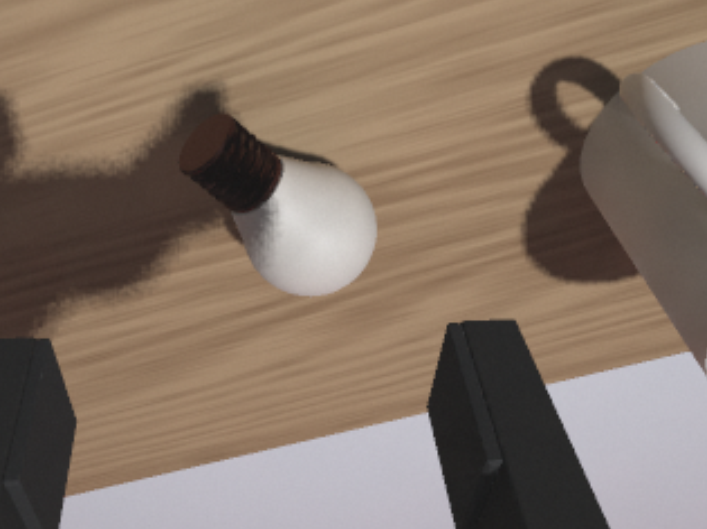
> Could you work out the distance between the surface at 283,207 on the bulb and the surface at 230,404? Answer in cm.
17.7 centimeters
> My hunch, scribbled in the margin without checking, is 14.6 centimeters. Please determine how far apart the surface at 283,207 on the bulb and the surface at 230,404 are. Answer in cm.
17.7 centimeters
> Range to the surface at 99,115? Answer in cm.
25.1 centimeters
